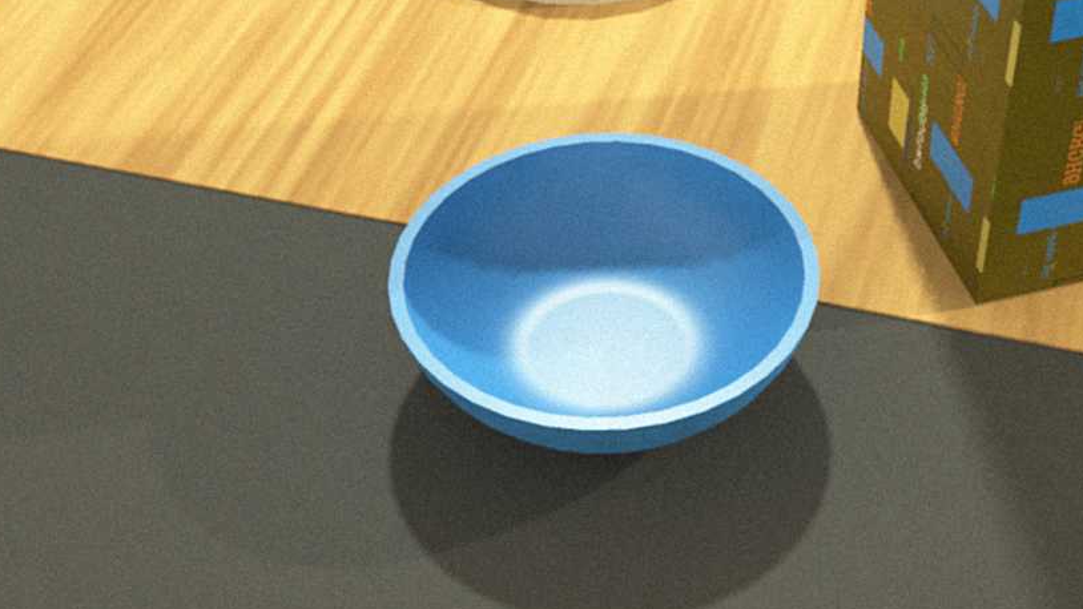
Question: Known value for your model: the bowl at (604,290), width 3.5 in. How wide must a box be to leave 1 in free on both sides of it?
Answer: 5.5 in

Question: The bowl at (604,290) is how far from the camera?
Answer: ~16.2 in

